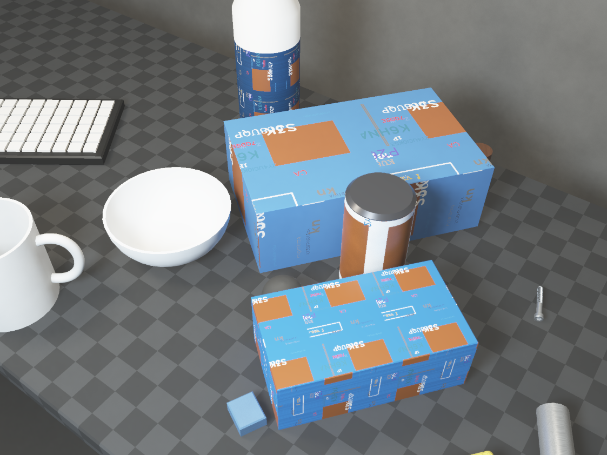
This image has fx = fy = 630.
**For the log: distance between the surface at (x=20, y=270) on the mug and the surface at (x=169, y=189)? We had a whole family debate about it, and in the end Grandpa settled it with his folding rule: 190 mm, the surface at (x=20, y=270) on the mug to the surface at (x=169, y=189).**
190 mm

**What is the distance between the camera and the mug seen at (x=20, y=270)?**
About 558 mm

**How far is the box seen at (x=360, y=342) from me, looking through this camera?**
About 511 mm

